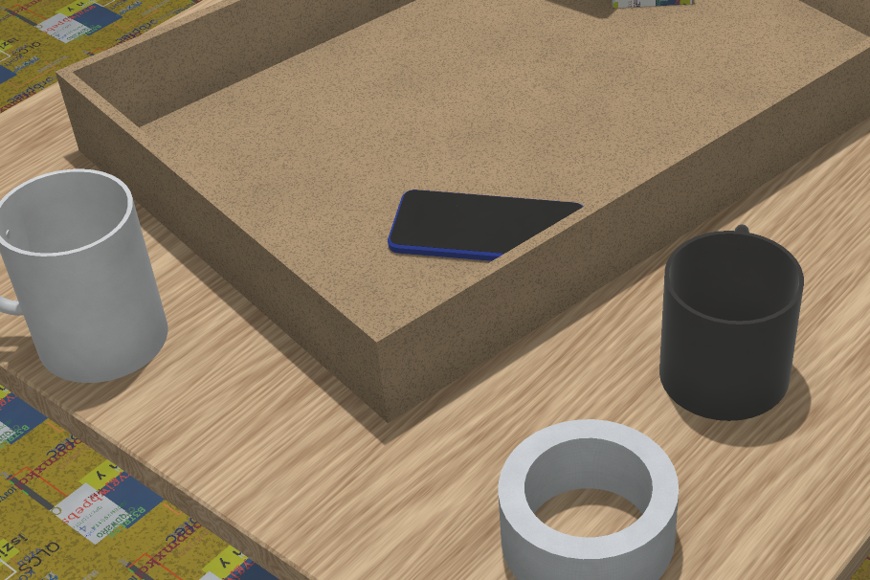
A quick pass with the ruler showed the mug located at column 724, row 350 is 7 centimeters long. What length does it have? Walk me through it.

Real size ≈ 7.0 cm (given)
So the length is 7.0 cm.
